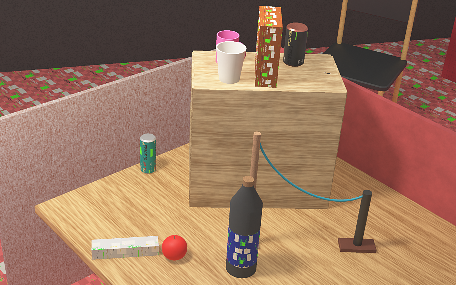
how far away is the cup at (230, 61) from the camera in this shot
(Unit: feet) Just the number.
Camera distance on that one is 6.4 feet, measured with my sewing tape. 6.4
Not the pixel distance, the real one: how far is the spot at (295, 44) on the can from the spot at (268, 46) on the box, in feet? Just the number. 0.6
